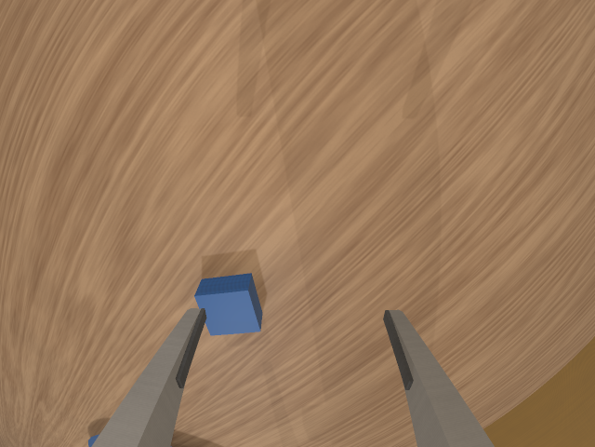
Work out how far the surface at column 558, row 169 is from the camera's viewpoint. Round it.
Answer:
15 cm
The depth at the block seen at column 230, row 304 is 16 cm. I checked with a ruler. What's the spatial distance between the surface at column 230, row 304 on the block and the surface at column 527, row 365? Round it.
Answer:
29 cm
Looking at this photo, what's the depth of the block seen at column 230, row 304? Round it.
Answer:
16 cm
